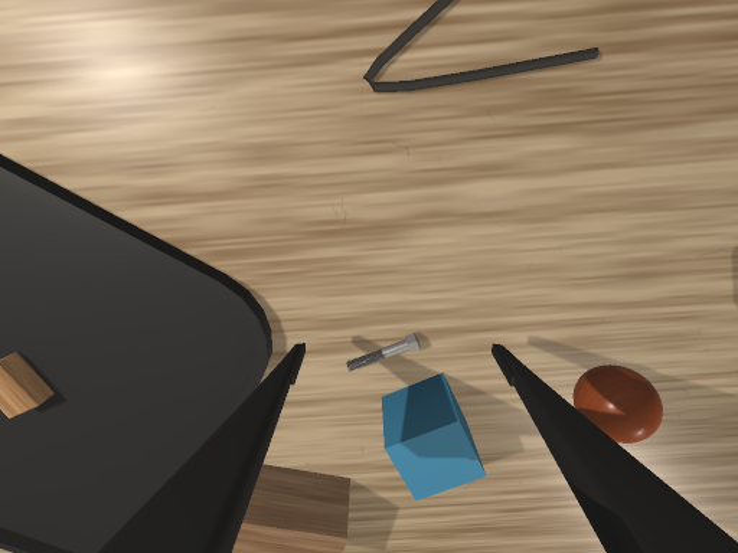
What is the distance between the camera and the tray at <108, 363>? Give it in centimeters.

20.5 cm

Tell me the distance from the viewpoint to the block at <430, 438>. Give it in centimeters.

17.8 cm

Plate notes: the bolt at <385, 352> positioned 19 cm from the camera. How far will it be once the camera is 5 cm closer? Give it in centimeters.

14 cm

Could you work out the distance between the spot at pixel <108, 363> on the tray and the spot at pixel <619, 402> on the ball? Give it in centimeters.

26 cm

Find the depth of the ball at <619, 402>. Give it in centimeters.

17.1 cm

